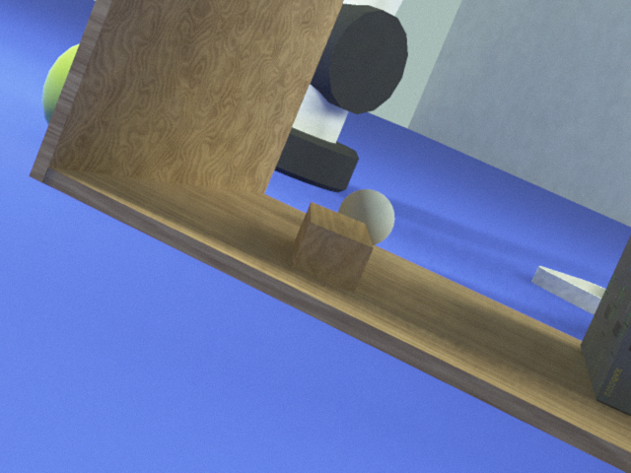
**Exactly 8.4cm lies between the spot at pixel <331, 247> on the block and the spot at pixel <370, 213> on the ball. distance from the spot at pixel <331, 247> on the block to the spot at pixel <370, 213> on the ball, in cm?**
8.4cm

